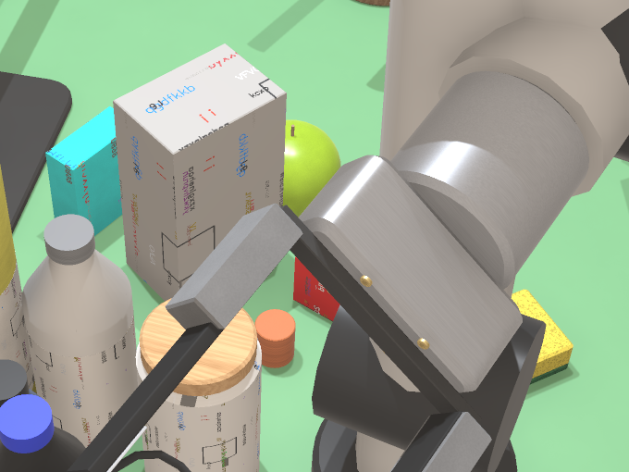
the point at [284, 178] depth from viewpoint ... 1074 mm.
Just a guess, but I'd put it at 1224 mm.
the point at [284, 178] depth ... 1074 mm.
